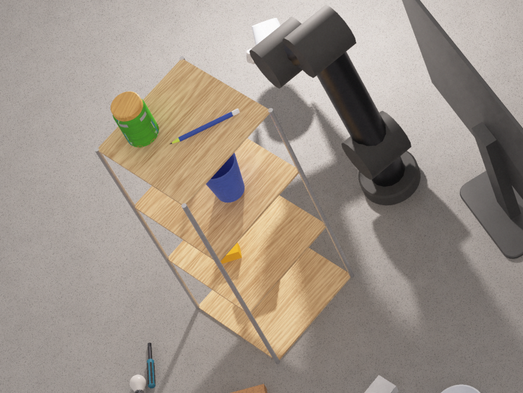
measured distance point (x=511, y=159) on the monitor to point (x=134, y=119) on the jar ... 2.4 feet
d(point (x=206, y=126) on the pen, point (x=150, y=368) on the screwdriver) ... 2.2 feet
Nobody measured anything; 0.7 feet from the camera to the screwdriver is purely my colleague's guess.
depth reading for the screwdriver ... 12.8 feet
